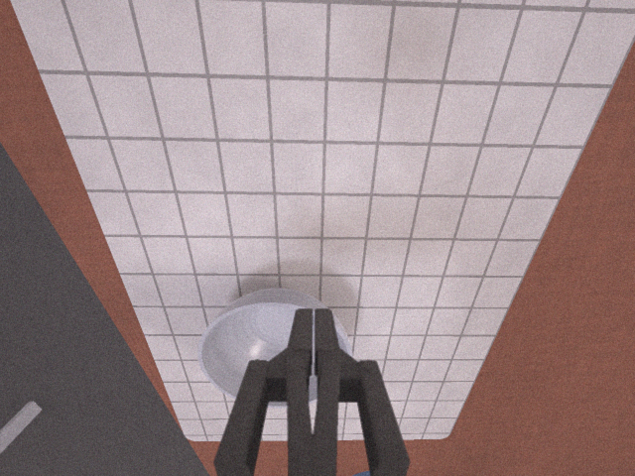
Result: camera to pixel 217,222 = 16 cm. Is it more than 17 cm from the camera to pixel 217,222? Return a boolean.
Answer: false
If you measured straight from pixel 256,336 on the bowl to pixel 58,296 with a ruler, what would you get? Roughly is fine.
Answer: Straight line: 163 cm.
